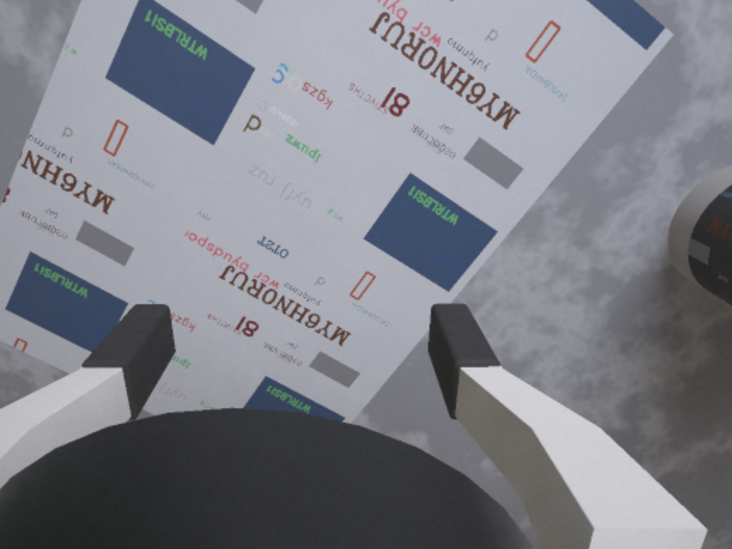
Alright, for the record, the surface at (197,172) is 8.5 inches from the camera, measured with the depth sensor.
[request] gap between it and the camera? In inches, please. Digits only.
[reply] 8.5
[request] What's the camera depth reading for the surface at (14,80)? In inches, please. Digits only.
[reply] 7.7
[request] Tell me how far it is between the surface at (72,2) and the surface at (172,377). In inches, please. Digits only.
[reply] 7.2
